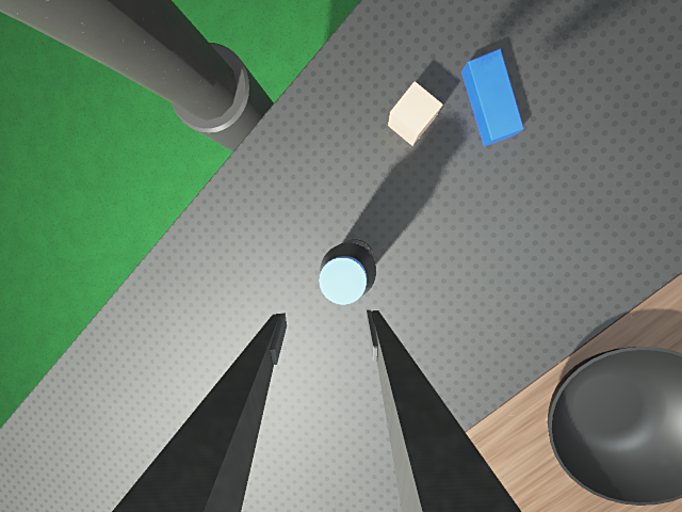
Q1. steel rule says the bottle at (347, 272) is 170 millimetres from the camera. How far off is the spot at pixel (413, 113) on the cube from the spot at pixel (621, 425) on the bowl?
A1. 382 millimetres.

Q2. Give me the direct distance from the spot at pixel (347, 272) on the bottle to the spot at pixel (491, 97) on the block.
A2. 226 millimetres.

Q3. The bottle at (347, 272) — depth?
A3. 170 millimetres.

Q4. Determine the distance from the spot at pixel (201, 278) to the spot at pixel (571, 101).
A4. 434 millimetres.

